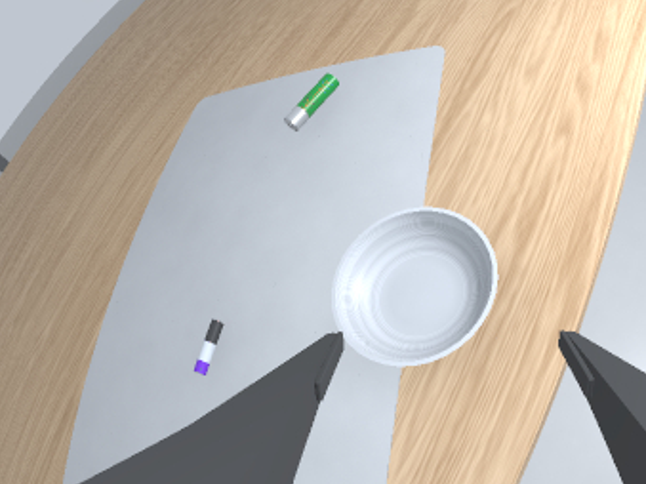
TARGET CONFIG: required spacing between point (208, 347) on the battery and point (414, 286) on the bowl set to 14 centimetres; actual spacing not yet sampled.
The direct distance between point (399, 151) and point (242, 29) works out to 41.7 centimetres.
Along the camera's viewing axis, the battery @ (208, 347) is 35.7 centimetres out.
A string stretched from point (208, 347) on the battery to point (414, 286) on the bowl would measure 16.9 centimetres.
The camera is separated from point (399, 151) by 37.7 centimetres.
